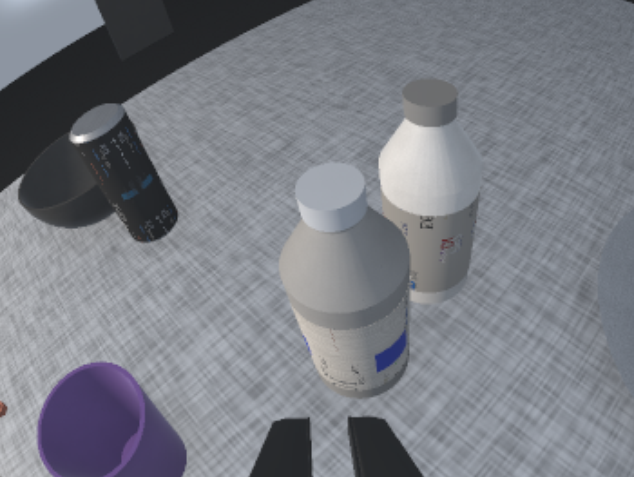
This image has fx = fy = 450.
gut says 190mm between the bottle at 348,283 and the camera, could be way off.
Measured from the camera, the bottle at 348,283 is 200mm away.
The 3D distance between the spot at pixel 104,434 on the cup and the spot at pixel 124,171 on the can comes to 210mm.
